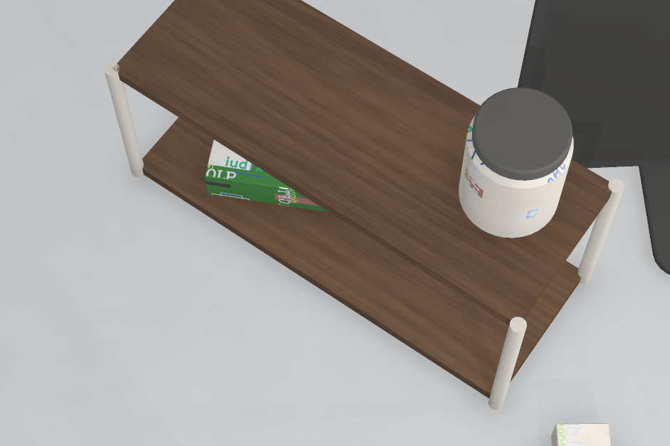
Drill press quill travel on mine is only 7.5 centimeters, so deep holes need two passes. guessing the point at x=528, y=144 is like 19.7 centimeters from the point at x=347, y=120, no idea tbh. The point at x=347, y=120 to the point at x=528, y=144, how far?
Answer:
20 centimeters
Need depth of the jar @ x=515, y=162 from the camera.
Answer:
112.7 centimeters
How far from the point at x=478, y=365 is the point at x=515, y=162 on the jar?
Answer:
29.7 centimeters
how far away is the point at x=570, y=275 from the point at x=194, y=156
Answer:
38.8 centimeters
